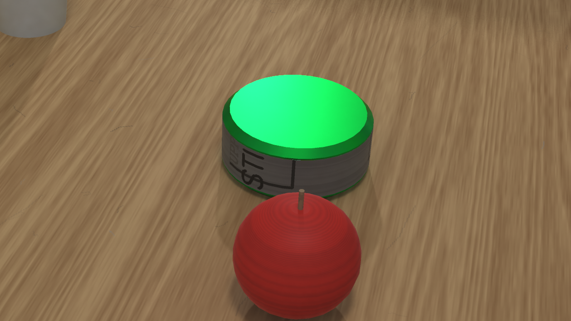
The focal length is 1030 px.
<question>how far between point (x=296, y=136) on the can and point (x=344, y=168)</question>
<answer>The direct distance between point (x=296, y=136) on the can and point (x=344, y=168) works out to 1.2 inches.</answer>
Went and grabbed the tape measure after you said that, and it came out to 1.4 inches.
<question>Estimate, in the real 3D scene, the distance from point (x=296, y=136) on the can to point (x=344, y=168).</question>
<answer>Straight-line distance, point (x=296, y=136) on the can to point (x=344, y=168): 1.4 inches.</answer>
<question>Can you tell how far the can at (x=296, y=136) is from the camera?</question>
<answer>The distance from the camera to the can at (x=296, y=136) is 24.6 inches.</answer>
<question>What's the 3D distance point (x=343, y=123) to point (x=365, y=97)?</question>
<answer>Measured in 3D, the distance from point (x=343, y=123) to point (x=365, y=97) is 4.2 inches.</answer>
